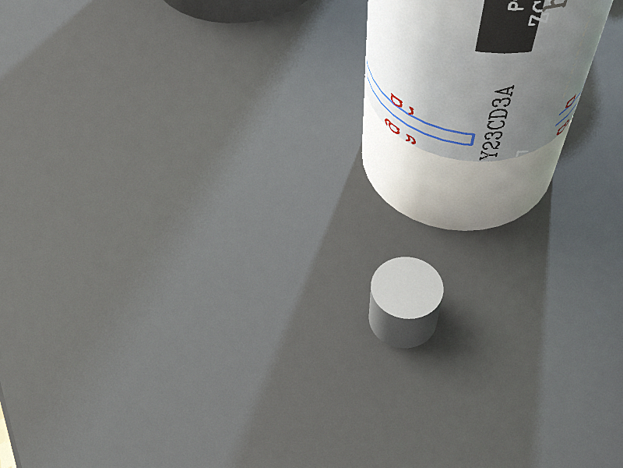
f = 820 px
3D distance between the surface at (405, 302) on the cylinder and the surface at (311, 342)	3.7 centimetres
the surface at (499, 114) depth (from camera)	25.7 centimetres
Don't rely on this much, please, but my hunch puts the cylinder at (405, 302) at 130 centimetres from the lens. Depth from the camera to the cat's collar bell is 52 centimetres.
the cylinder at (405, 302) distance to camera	26.8 centimetres
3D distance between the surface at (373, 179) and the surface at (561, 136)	7.2 centimetres
